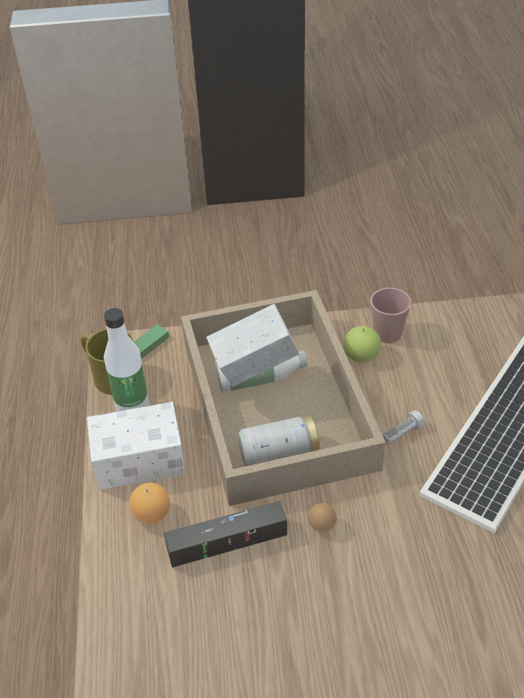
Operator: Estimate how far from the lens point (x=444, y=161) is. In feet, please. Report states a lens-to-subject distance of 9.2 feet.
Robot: 9.2 feet
